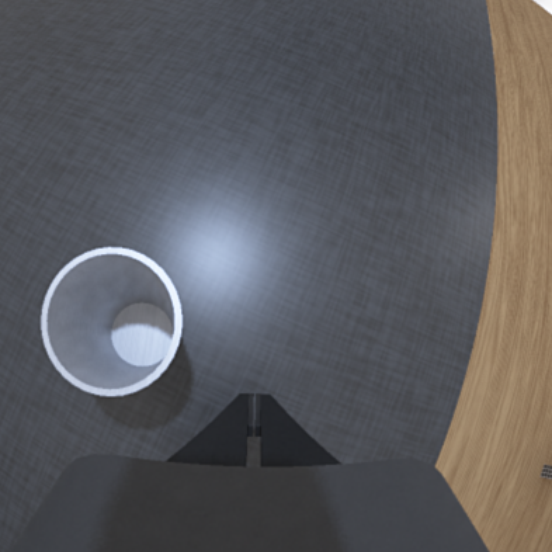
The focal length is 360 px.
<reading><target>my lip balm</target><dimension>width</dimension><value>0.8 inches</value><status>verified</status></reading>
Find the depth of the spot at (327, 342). 9.6 inches.
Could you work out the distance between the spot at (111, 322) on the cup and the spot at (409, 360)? 8.3 inches.
